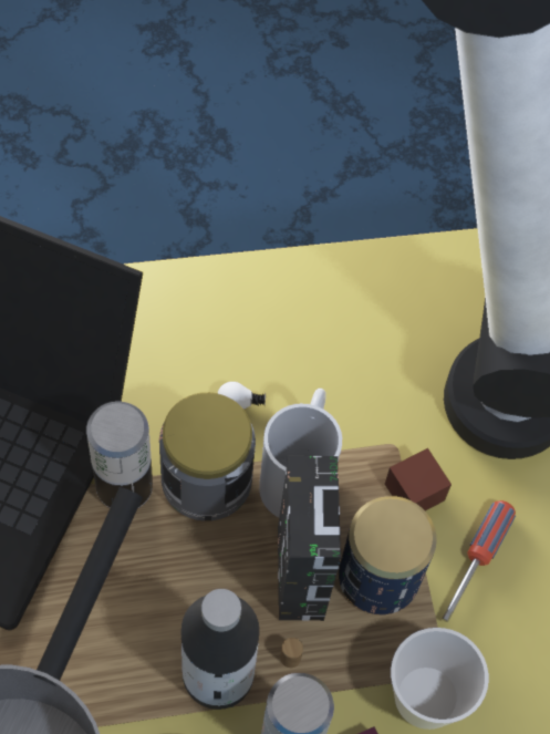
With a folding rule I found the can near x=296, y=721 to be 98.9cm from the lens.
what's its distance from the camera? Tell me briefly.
It's 98.9cm.
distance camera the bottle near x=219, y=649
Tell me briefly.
98.7cm.
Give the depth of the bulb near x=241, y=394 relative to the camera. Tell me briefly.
119.7cm.
